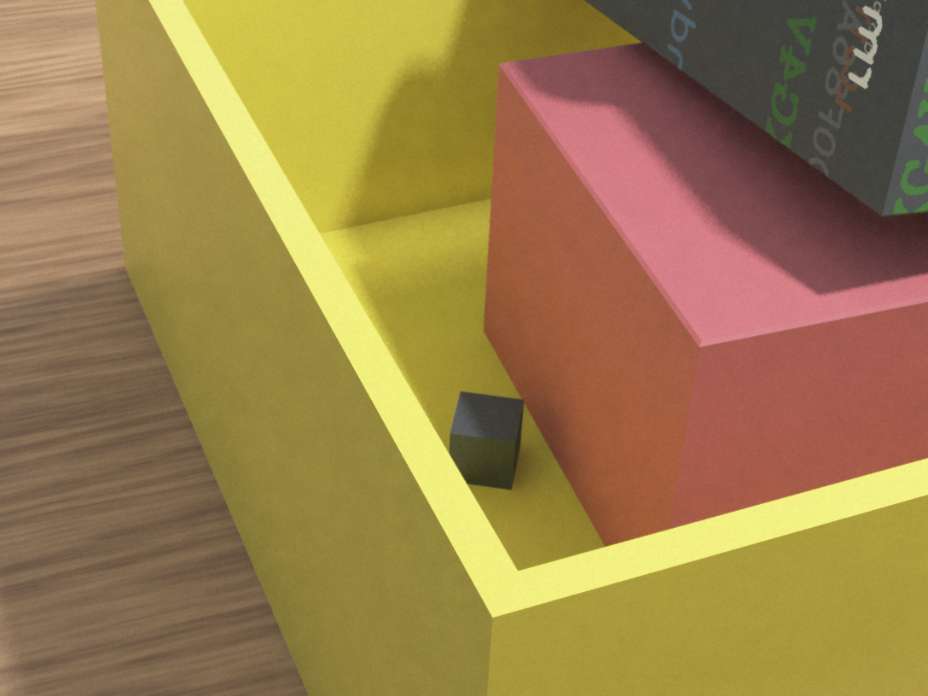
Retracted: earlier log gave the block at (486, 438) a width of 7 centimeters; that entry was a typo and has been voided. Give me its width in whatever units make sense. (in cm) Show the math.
Distance from the camera: about 41.7 cm
Edge pixels: (449, 435), (519, 445)
Span in pixels = sqrt((519 - 449)^2 + (445 - 435)^2) = 71 px
Focal length: about 1700 px
True span = distance from the camera * span in pixels / focal length = 41.7 * 71 / 1700 = 1.7 cm
